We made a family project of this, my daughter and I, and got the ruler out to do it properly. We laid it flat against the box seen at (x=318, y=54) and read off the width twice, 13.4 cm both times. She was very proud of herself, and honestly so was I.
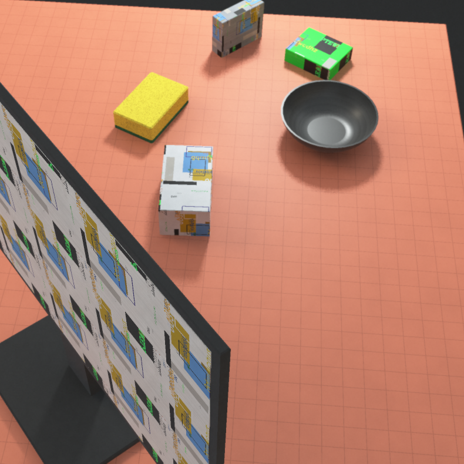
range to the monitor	100.3 cm
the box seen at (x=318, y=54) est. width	13.4 cm
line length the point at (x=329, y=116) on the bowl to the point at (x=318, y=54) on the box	17.6 cm
